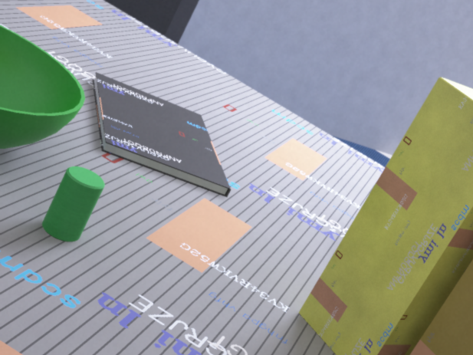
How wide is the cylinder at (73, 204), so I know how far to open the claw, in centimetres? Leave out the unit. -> 2.6
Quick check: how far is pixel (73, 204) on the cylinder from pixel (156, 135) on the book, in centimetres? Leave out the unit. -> 25.7
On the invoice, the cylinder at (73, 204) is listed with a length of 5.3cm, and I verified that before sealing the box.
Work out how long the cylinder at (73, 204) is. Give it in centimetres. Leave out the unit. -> 5.3
